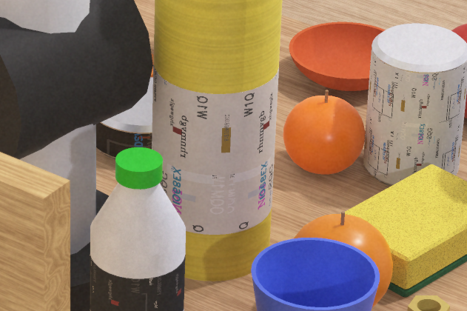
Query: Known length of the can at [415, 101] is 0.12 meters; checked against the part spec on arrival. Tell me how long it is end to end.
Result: 0.12 meters.
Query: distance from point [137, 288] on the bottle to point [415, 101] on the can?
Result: 0.36 meters.
